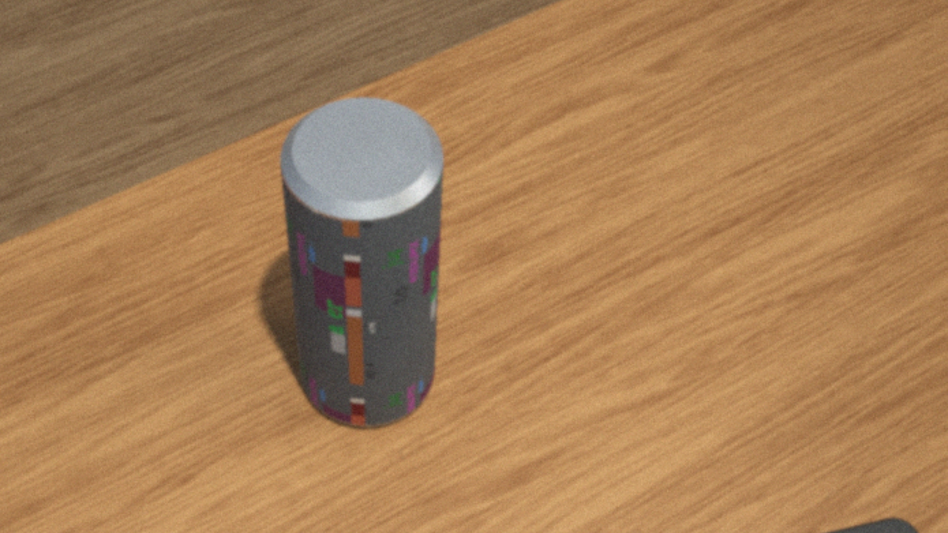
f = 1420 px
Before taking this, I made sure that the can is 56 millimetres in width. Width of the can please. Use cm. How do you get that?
Physical span ≈ 5.6 cm, as given
So the width is 5.6 cm.
